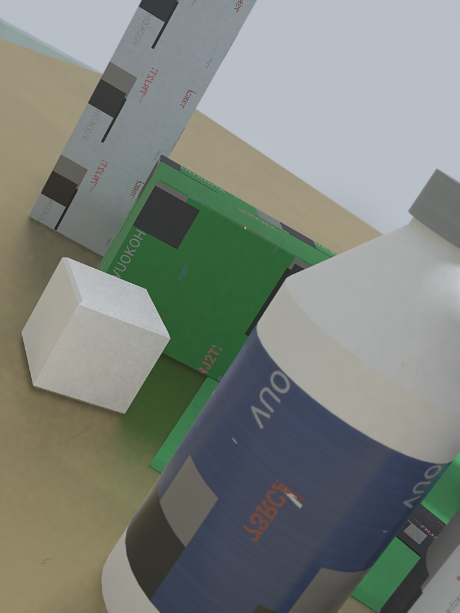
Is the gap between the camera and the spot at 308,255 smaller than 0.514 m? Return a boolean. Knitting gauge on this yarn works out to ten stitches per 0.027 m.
true
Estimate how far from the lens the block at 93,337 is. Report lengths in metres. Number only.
0.321
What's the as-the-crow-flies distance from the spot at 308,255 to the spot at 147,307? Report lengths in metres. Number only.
0.111
